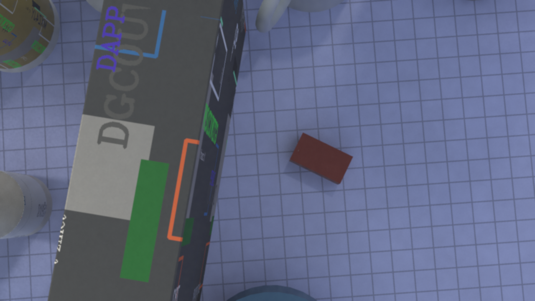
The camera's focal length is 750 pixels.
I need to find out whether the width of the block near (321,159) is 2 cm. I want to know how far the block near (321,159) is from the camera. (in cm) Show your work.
Physical size ≈ 2.3 cm
Edge pixels: (314, 172), (328, 144)
Apparent size = √((328 - 314)² + (172 - 144)²) = 31 px
Depth = focal length · physical size / apparent size = 750 · 2.3 / 31 = 55.6 cm
